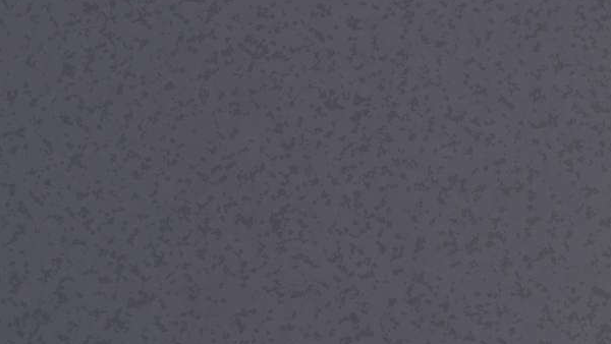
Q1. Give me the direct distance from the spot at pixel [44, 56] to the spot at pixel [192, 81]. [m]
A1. 0.17 m

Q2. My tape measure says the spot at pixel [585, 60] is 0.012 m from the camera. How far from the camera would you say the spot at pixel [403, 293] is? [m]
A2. 2.13 m

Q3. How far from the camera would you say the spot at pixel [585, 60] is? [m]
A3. Roughly 2.19 m. The 0.012 m figure must have the wrong number or unit.

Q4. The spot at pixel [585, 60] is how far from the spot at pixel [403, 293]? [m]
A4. 0.32 m

